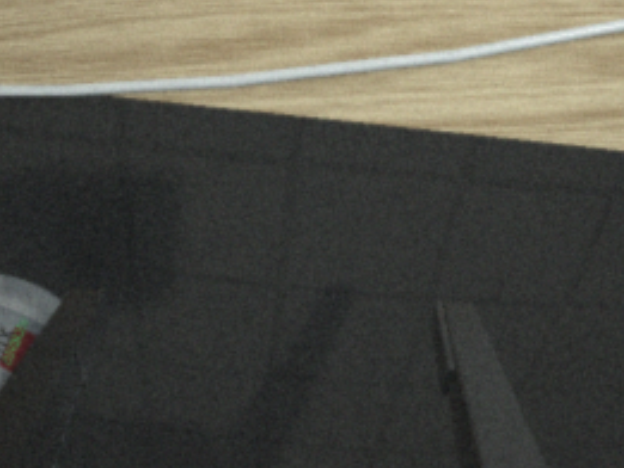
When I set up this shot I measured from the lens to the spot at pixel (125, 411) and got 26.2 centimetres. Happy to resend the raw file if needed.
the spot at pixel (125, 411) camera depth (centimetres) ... 26.2
